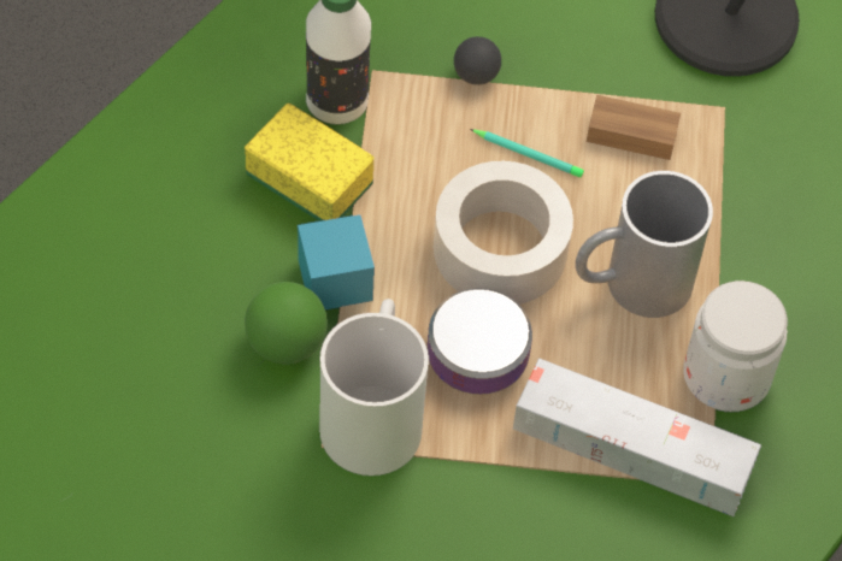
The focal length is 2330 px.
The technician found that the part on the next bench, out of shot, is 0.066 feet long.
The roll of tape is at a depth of 6 feet.
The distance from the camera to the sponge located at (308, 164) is 6 feet.
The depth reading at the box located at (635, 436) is 6 feet.
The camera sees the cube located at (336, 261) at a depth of 6 feet.
